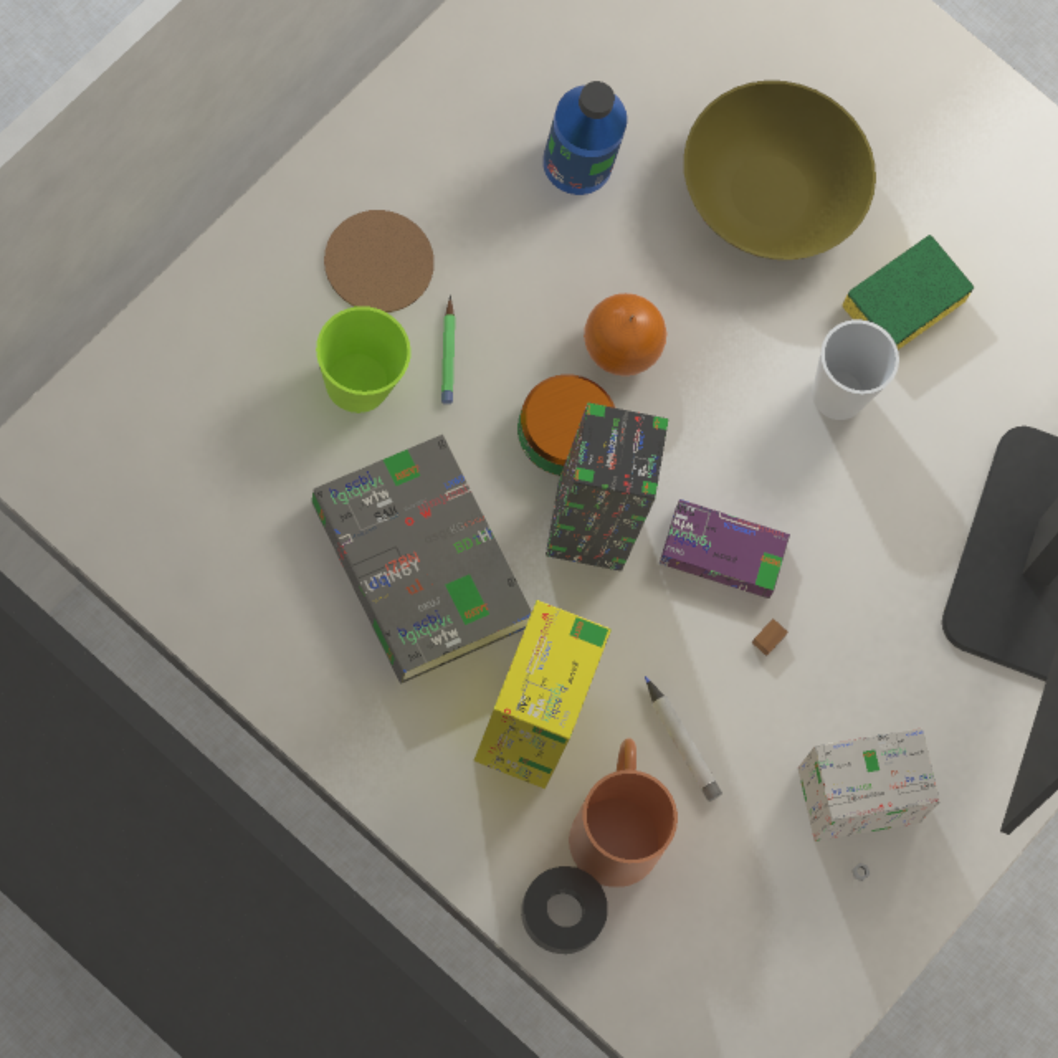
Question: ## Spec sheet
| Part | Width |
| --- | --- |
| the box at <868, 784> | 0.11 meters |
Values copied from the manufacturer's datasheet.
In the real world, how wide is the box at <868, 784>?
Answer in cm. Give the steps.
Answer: Real span: about 11.0 cm (as stated)
No estimate is needed, so the answer is 11.0 cm.
